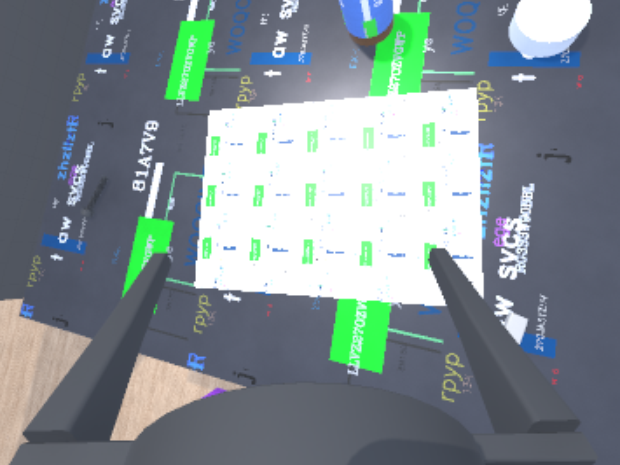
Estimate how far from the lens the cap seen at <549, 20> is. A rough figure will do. 12 in.
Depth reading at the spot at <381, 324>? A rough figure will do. 14 in.
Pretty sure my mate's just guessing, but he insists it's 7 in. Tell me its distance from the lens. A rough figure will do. 14 in.
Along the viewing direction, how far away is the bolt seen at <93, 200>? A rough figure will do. 18 in.
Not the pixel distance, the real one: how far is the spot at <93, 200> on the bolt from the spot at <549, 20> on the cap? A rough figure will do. 21 in.
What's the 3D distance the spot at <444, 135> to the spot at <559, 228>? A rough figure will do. 5 in.
